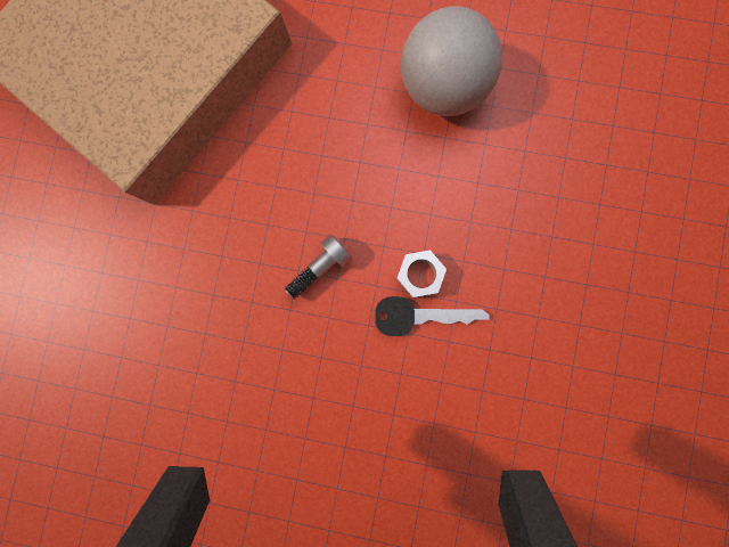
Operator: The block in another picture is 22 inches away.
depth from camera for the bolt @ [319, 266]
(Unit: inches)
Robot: 8.2
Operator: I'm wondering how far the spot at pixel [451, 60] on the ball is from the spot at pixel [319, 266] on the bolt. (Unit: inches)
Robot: 3.9
